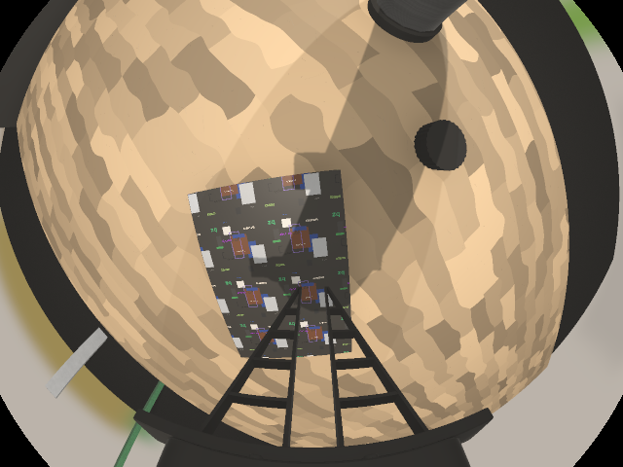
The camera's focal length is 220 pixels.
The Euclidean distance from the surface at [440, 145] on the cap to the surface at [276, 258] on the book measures 7.8 inches.
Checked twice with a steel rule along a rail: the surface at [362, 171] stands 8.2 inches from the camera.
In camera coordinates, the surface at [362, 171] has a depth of 8.2 inches.
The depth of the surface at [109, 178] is 8 inches.
